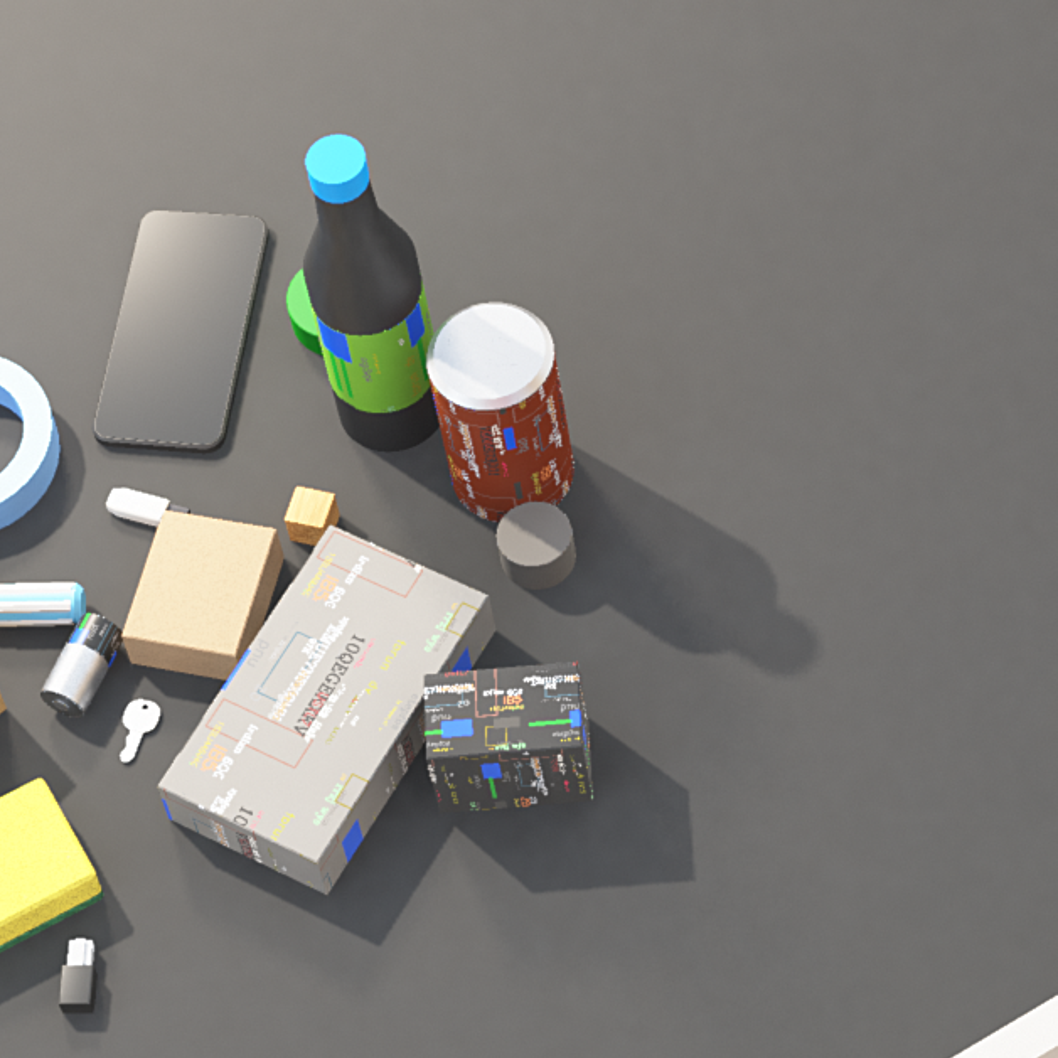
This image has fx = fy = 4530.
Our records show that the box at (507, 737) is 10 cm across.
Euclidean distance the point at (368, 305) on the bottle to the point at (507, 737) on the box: 29 cm
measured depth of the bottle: 286 cm
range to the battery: 292 cm
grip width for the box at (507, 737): 10 cm
